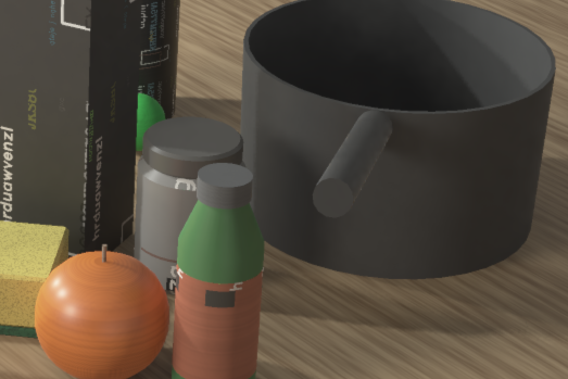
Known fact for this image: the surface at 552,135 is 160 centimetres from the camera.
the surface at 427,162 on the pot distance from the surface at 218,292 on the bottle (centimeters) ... 21
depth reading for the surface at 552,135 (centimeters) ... 160
